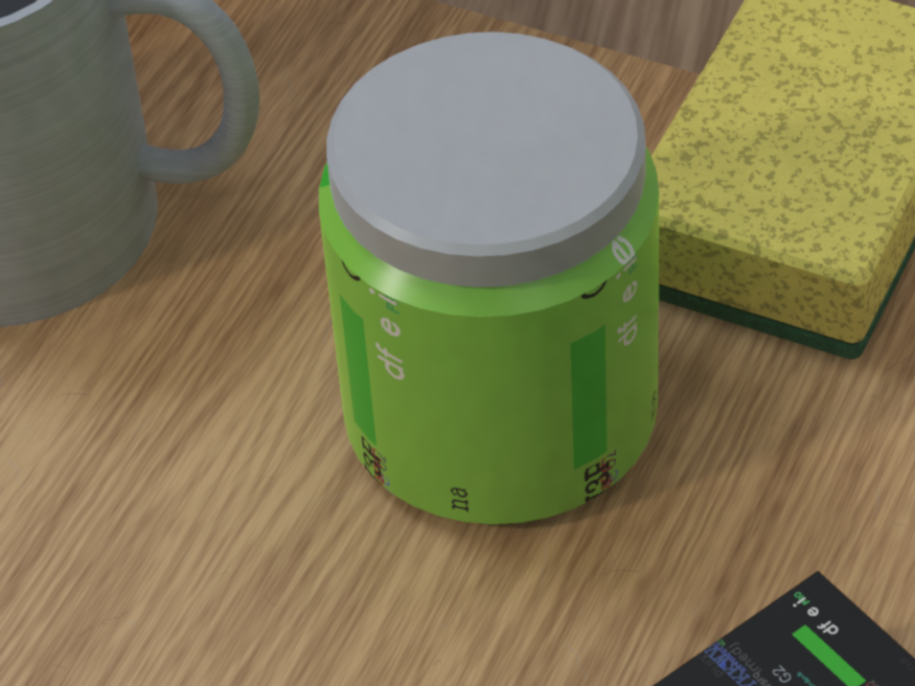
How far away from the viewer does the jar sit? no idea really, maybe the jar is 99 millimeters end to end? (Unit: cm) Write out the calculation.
Actual size ≈ 13.0 cm
Opposite edges: (489, 33), (489, 523)
Size in the image = 523 - 33 = 490 px
Focal length ≈ 2900 px
Depth = focal length × actual size / size in the image = 2900 × 13.0 / 490 = 76.9 cm
